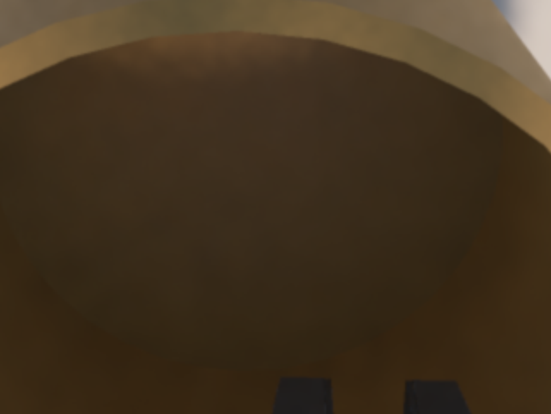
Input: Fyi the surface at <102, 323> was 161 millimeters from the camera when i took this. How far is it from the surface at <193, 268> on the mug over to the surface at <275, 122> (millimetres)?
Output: 23
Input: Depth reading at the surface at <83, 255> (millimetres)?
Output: 157
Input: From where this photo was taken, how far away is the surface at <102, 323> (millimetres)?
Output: 161
